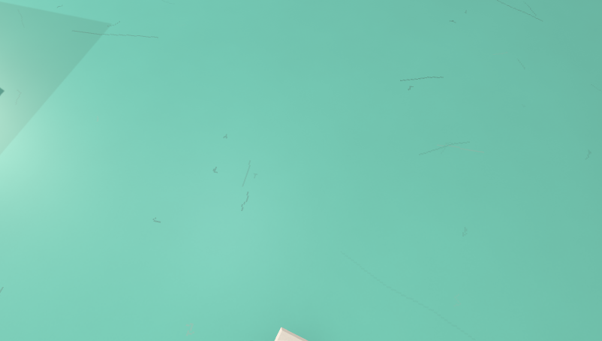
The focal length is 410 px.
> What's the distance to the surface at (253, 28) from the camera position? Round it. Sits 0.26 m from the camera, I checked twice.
0.26 m
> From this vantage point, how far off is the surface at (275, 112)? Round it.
0.22 m
